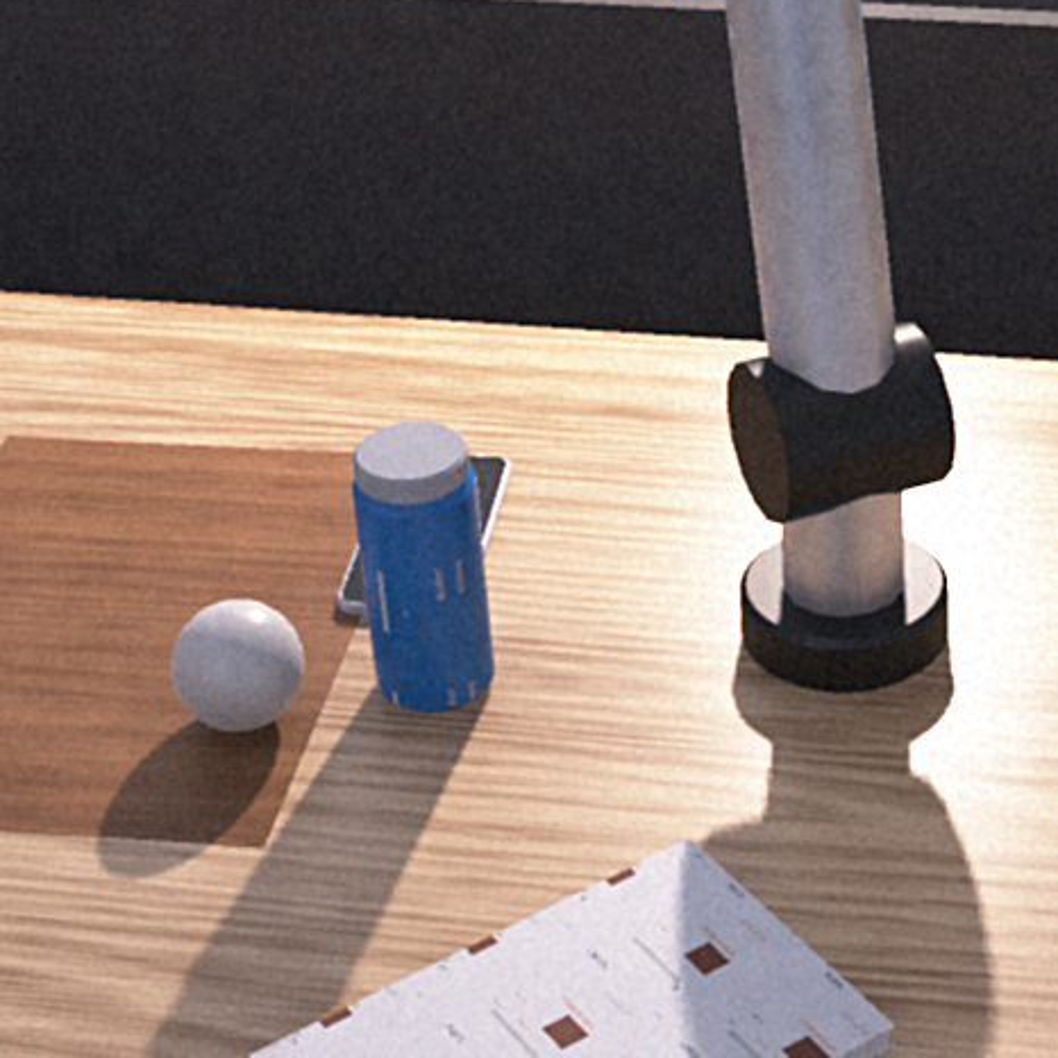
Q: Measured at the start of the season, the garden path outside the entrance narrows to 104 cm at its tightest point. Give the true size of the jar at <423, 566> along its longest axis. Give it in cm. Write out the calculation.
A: Distance ≈ 152.9 cm
Opposite edges: (407, 423), (439, 712)
Size in the image = √((439 − 407)² + (712 − 423)²) = 291 px
Focal length ≈ 3020 px
Actual size = distance × size in the image / focal length = 152.9 × 291 / 3020 = 14.7 cm
